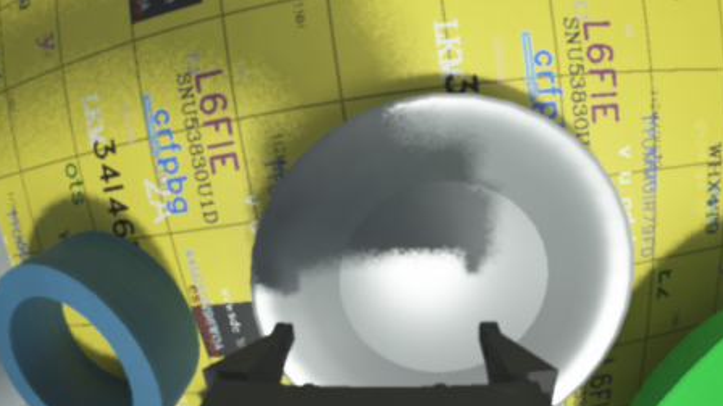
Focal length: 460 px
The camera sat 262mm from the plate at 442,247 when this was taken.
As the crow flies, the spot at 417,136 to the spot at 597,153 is 111mm.
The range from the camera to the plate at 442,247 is 262mm.
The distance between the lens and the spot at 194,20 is 246mm.
